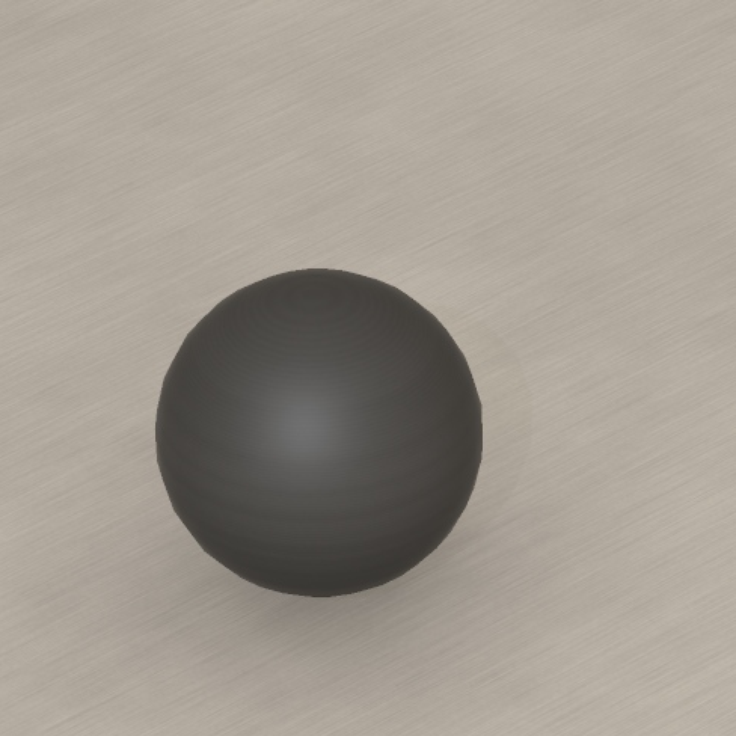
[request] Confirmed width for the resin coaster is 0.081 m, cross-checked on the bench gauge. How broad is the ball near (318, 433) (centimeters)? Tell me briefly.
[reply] The ball near (318, 433): about 5.6 centimeters.
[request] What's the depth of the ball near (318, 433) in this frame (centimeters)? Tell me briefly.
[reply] About 115.5 centimeters from the camera.
